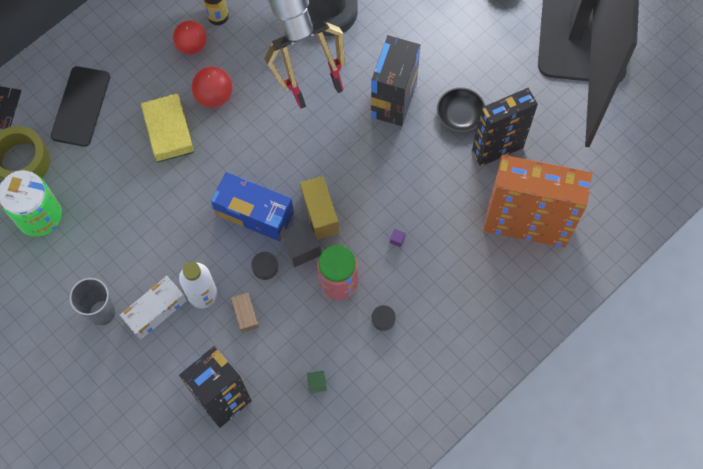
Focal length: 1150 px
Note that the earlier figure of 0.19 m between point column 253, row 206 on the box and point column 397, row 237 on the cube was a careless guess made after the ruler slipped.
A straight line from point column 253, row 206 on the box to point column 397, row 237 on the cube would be 0.27 m long.
